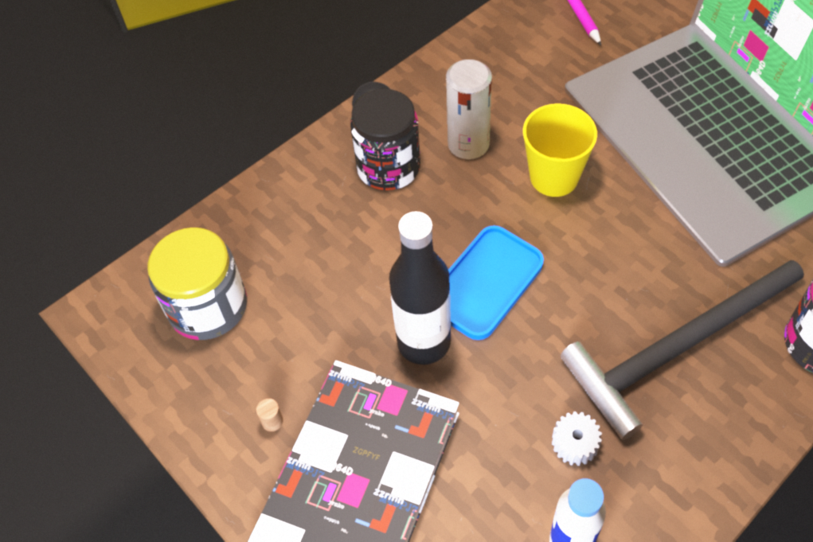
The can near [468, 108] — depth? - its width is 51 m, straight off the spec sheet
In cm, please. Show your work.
51 m can't be right, so I'll go by the picture.
Actual span ~ 5.1 cm
Edges: (447, 109), (490, 109)
Span in pixels = 490 - 447 = 43 px
Focal length ~ 960 px
Depth = focal length * actual span / span in pixels = 960 * 5.1 / 43 = 113.9 cm
